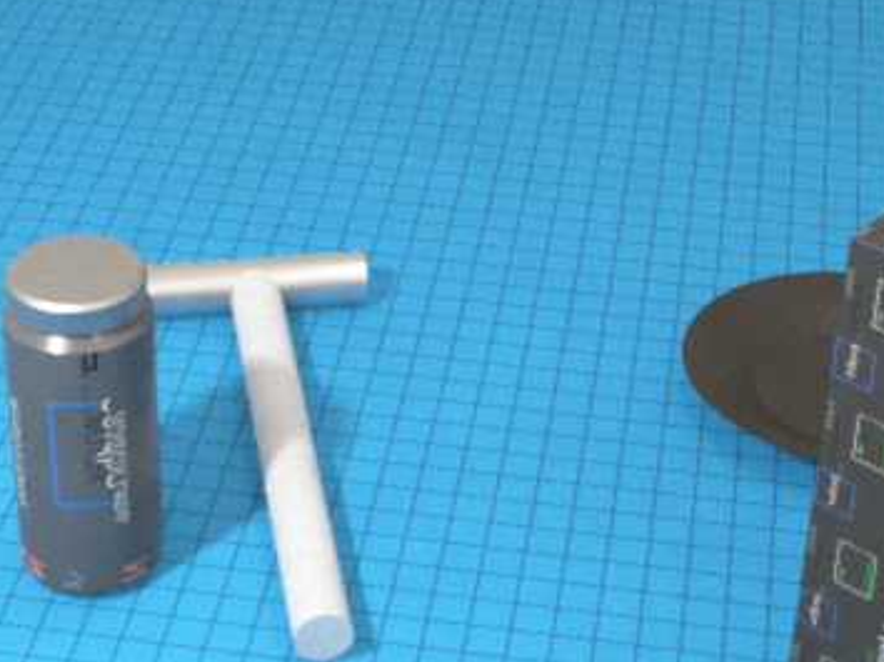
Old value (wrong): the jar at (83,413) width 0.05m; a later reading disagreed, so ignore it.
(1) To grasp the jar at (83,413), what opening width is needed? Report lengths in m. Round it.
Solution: 0.06m
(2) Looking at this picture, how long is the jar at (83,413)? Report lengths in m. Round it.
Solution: 0.15m
